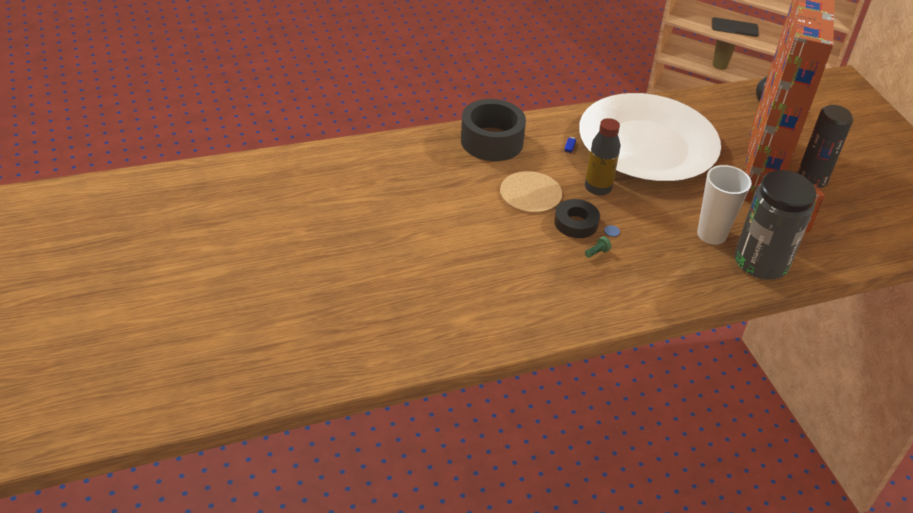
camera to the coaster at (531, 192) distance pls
The coaster at (531, 192) is at a depth of 150cm.

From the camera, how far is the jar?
The z-distance from the camera to the jar is 135cm.

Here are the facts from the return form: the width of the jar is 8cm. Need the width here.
Width-wise, the jar comes in at 8cm.

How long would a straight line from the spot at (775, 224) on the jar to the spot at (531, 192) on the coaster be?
The spot at (775, 224) on the jar and the spot at (531, 192) on the coaster are 37cm apart.

